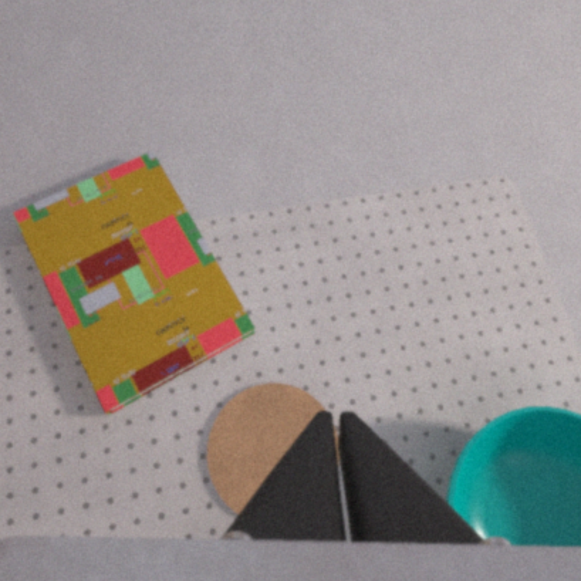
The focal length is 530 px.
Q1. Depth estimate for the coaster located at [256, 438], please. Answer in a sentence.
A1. I'd estimate 0.395 m.

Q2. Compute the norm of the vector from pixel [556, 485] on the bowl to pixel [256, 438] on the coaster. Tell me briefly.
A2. Estimated: 0.221 m.

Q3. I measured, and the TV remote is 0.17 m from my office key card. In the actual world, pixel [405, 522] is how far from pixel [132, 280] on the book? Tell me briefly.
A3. Looks like 0.357 m.

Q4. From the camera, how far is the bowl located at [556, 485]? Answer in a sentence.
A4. I'd estimate 0.399 m.

